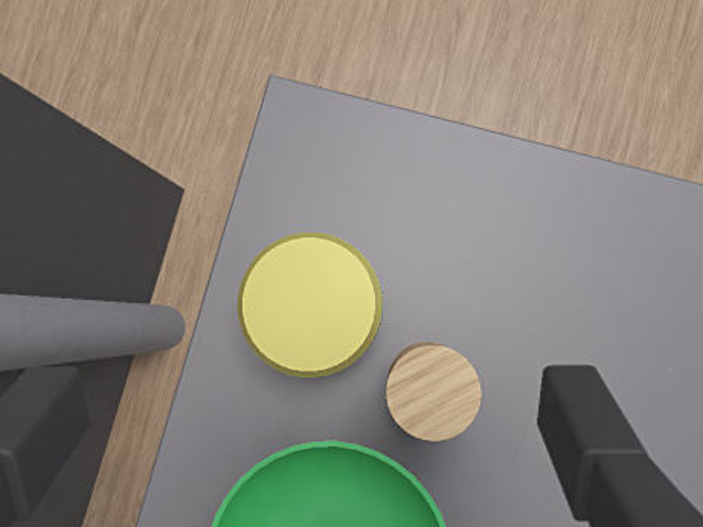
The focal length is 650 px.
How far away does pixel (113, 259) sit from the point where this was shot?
109.4 cm

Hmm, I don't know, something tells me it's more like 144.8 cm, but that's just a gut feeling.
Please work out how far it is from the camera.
109.4 cm

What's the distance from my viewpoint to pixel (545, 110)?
128.9 cm

